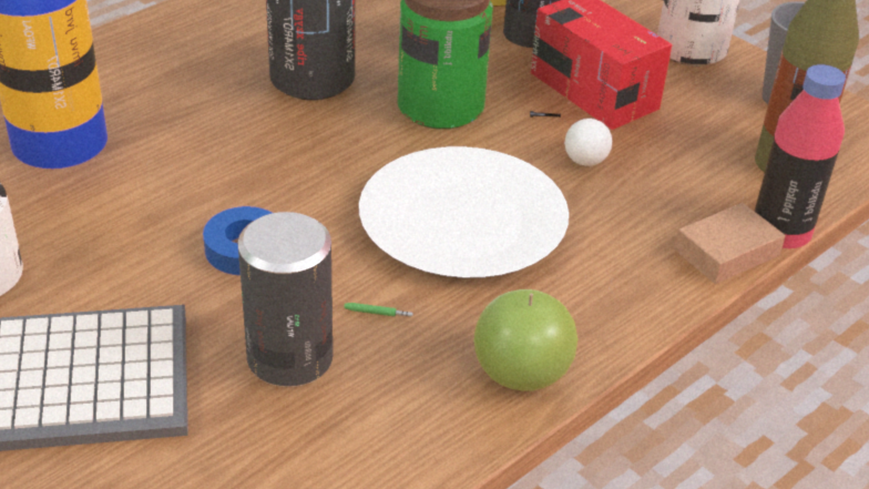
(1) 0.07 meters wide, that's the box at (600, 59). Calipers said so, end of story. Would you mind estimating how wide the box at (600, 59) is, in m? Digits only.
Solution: 0.07
